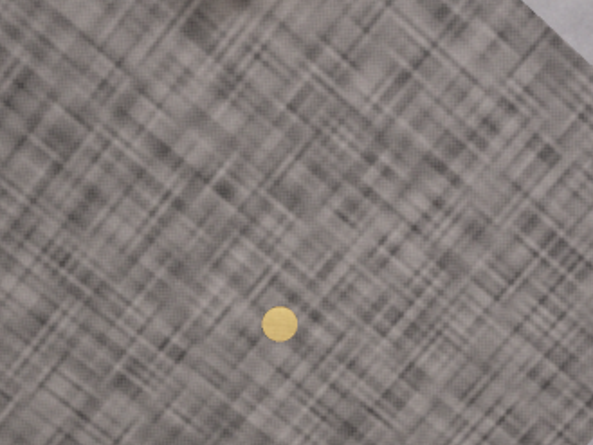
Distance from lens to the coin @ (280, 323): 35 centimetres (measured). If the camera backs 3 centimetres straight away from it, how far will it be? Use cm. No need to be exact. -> 38 centimetres.
